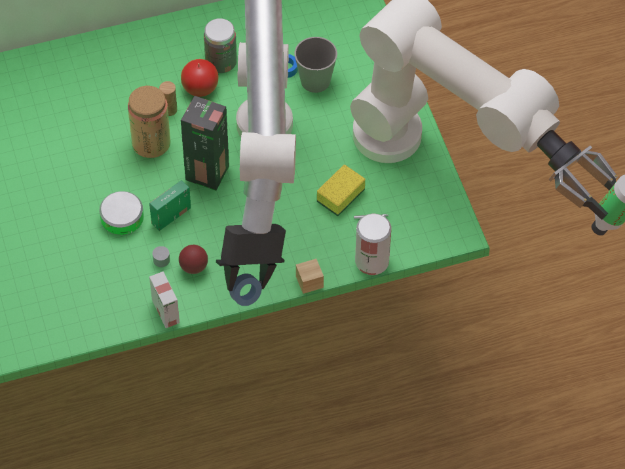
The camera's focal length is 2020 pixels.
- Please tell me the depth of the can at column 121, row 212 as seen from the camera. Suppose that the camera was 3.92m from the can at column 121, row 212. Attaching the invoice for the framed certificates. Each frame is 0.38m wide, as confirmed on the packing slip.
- 3.92m
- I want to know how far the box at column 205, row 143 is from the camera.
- approx. 3.87m
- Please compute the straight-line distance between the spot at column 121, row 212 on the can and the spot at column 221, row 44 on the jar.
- approx. 0.42m
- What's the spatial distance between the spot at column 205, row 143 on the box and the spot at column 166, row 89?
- approx. 0.22m
